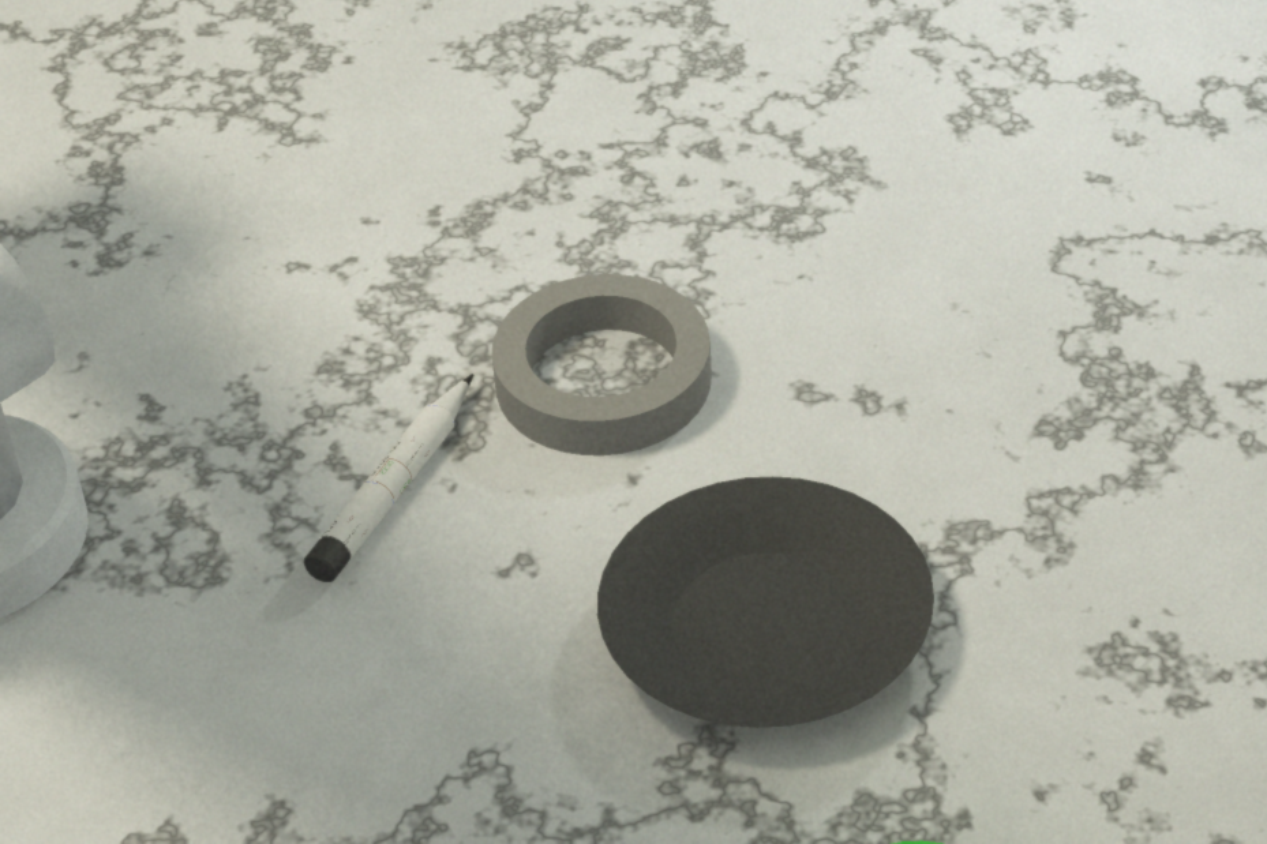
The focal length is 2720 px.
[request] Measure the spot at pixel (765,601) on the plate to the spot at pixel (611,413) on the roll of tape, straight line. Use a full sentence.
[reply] The segment joining the spot at pixel (765,601) on the plate and the spot at pixel (611,413) on the roll of tape has a length of 0.4 feet.
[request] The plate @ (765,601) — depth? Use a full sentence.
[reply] The camera depth at the plate @ (765,601) is 4.2 feet.
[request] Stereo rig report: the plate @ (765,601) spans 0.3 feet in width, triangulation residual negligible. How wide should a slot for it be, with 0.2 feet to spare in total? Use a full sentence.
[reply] That would be 0.5 feet.
